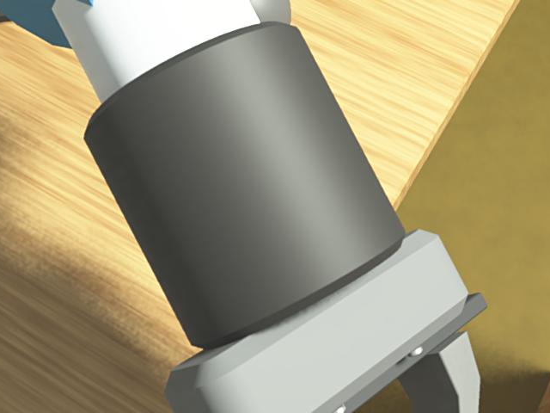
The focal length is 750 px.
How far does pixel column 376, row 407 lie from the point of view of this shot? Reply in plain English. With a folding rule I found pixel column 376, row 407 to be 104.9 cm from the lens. 104.9 cm from the camera.
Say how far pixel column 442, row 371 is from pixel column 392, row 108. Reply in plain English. 20.4 cm
